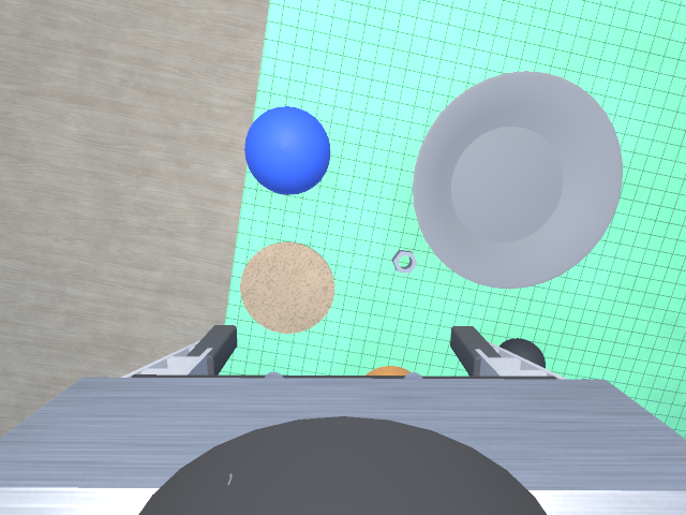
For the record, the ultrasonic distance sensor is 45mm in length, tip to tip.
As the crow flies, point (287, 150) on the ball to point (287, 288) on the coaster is 132mm.
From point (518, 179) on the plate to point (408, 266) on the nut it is 124mm.
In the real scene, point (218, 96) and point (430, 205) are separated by 923mm, point to point.
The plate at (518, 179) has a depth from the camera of 324mm.
